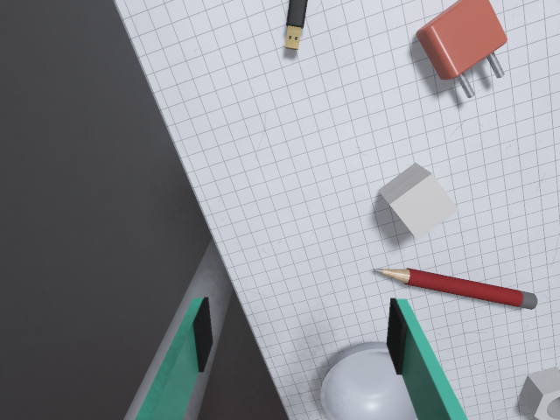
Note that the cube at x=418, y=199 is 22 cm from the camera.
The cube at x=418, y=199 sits 22 cm from the camera.
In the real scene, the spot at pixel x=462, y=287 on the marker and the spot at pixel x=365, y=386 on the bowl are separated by 12 cm, point to point.
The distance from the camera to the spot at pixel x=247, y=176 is 25 cm.
